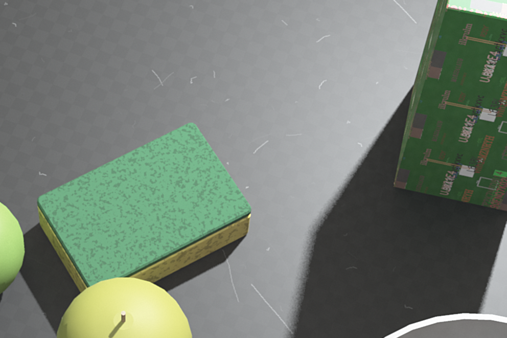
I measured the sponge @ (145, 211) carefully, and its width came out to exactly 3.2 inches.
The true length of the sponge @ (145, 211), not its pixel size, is 4.7 inches.
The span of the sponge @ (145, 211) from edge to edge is 3.2 inches.
